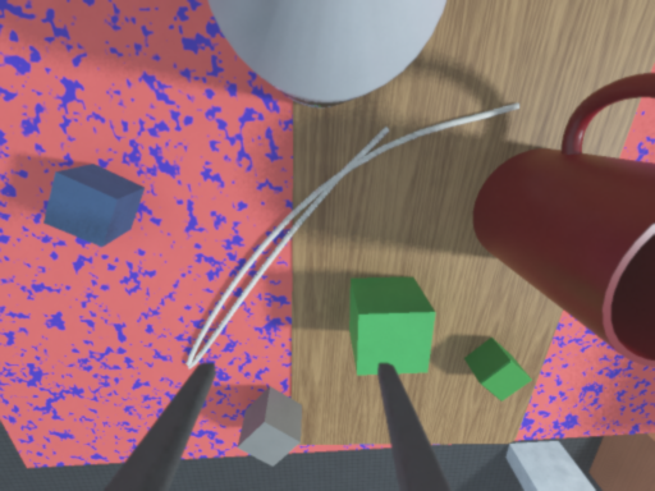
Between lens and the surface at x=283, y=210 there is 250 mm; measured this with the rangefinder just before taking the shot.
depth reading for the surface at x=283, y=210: 250 mm
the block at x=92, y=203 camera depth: 205 mm
